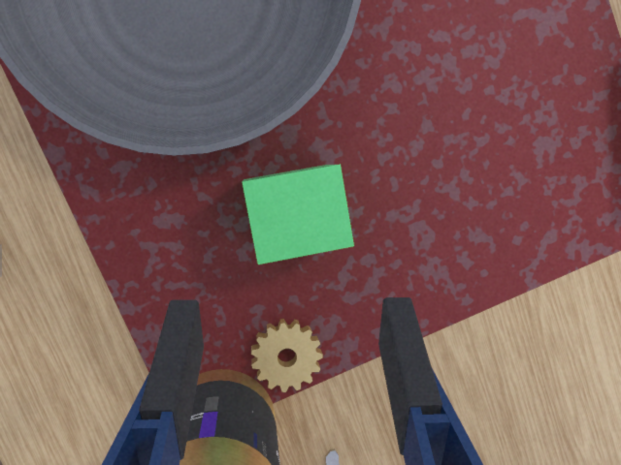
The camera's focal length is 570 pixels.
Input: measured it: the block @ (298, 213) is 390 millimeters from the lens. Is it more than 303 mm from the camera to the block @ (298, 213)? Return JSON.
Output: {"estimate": true}
